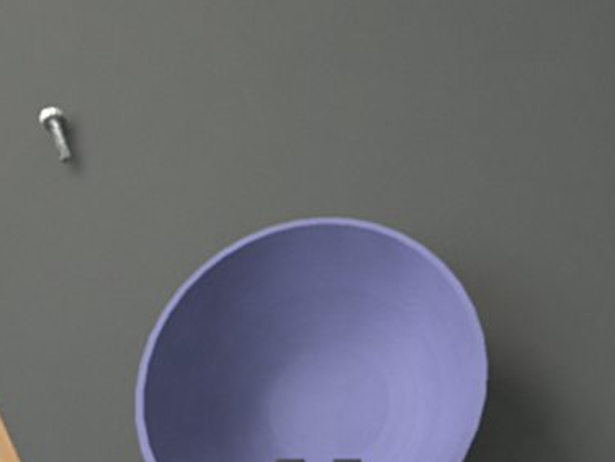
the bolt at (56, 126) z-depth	410 mm
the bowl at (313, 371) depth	288 mm
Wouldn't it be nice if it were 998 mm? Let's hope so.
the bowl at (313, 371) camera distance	288 mm
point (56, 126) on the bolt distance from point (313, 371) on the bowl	234 mm
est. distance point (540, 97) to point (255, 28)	193 mm
